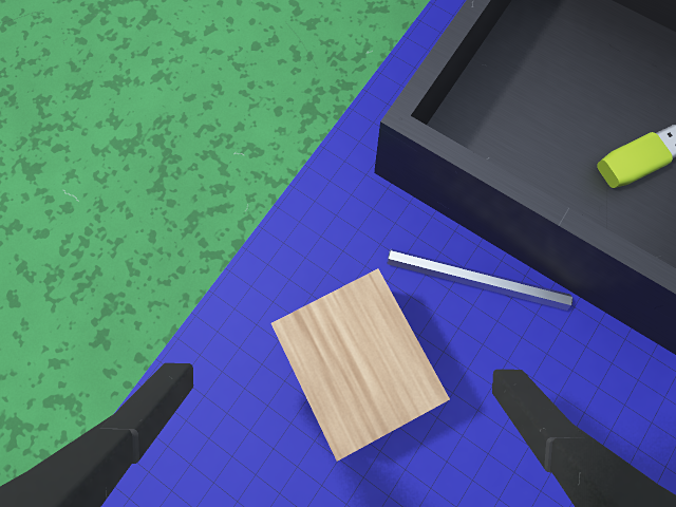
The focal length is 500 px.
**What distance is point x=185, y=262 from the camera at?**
215 mm

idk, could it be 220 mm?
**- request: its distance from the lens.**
215 mm

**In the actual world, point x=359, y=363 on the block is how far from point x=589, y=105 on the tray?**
161 mm

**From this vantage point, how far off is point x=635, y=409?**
196 mm

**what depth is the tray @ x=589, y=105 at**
226 mm

